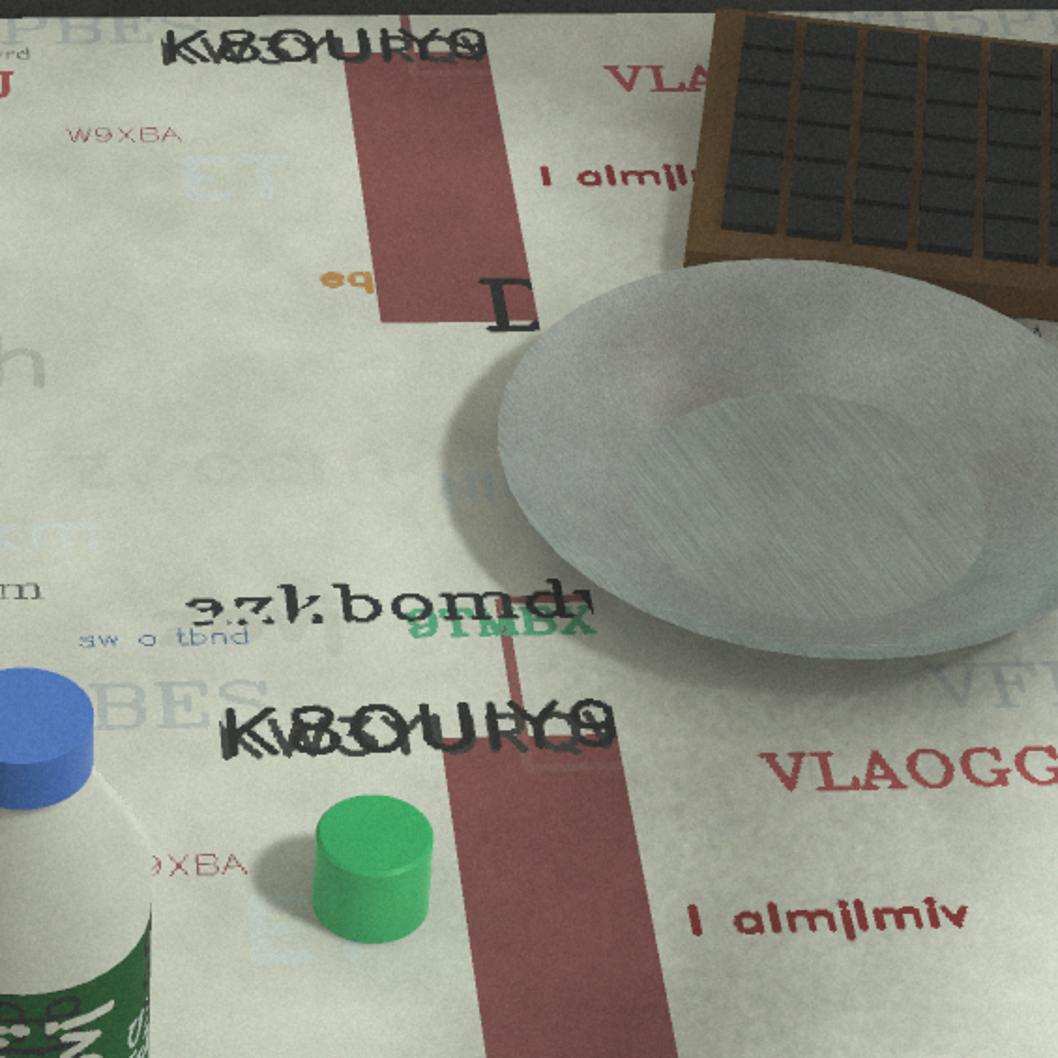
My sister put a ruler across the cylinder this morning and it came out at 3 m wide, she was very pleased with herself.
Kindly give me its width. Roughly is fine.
About 3 cm, going by the photo. Is 3 m a typo?

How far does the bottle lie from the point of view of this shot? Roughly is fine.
It's 92 cm away.

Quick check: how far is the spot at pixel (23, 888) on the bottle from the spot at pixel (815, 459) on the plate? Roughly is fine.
Around 36 cm, point to point.

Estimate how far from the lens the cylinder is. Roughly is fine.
Its depth is about 105 cm.

